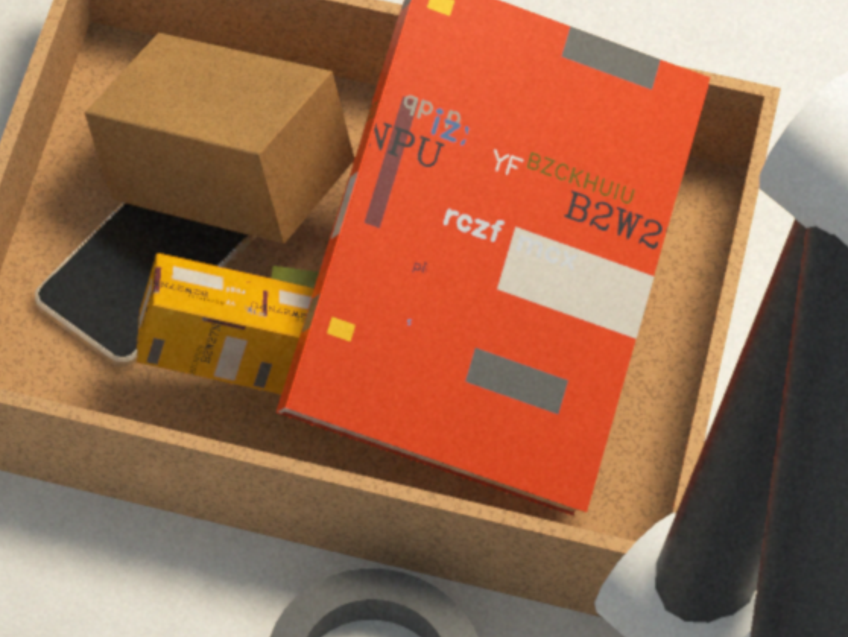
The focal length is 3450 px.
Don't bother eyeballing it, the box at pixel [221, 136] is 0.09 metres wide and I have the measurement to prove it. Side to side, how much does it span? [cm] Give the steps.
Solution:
Real size = 9.0 cm (from the question)
So the width is 9.0 cm.
